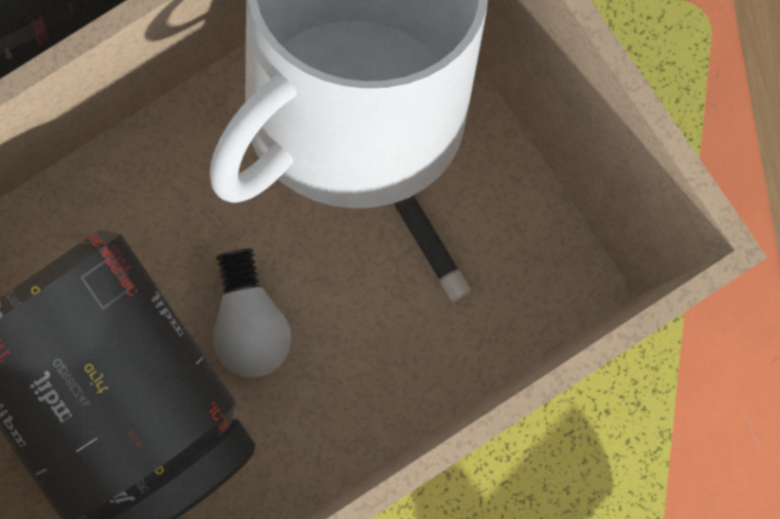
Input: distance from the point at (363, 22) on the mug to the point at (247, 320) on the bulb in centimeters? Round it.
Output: Around 13 centimetres.
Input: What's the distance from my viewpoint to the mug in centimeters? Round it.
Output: Around 85 centimetres.
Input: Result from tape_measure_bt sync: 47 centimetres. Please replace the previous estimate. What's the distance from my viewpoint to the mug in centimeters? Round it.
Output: 47 centimetres.
